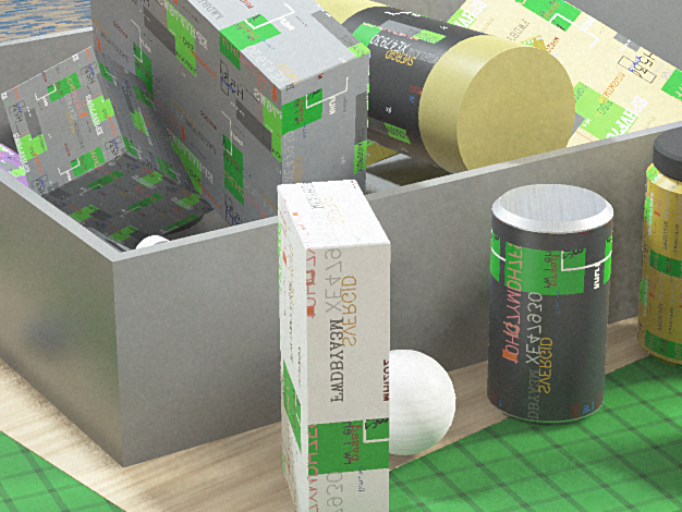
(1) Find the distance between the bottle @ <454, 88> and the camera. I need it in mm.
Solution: 1151mm
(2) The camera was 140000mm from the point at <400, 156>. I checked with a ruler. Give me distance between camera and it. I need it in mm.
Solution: I think there's been a mix-up: it looks like 1492mm, not 140000mm.
